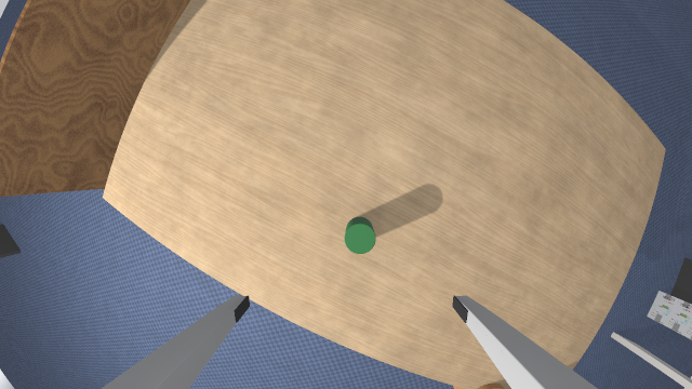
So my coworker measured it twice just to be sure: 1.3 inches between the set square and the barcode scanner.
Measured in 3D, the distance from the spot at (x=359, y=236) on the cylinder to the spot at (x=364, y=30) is 12 inches.
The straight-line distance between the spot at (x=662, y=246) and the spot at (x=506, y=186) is 80 inches.
